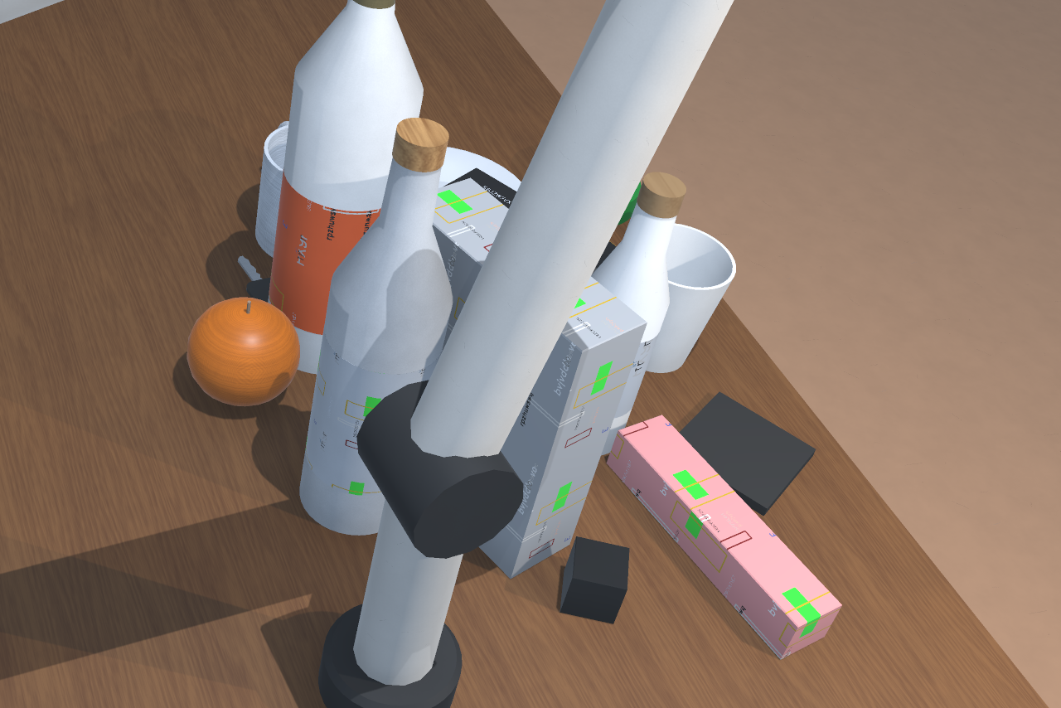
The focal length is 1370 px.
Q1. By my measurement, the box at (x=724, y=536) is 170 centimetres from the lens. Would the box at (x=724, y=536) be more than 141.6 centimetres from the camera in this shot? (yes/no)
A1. yes

